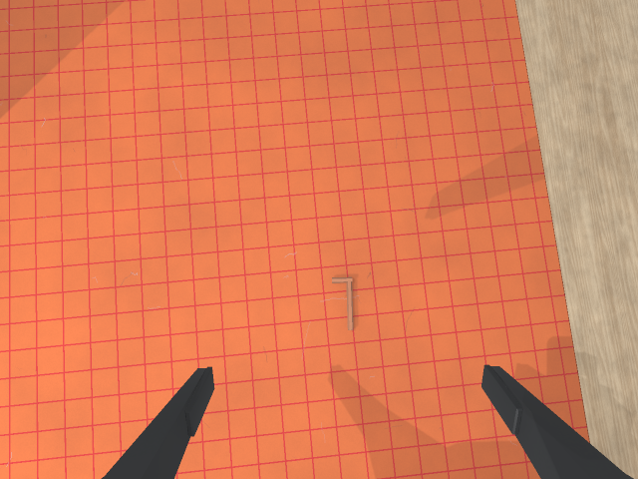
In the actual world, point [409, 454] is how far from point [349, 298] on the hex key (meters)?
0.104 metres.
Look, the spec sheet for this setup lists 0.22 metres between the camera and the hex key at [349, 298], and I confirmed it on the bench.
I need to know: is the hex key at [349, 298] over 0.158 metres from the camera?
Yes.
